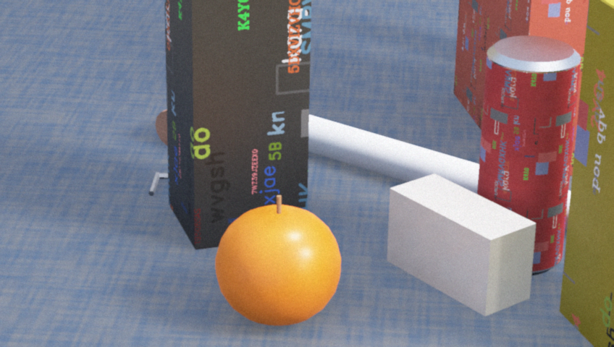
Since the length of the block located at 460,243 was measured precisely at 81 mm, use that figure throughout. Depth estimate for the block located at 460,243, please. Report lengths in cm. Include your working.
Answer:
Actual size = 8.1 cm (your figure)
Endpoints: (389, 209), (530, 280)
Size in the image = √((530 − 389)² + (280 − 209)²) = 158 px
Focal length ≈ 1580 px
Distance = focal length × actual size / size in the image = 1580 × 8.1 / 158 = 81.0 cm
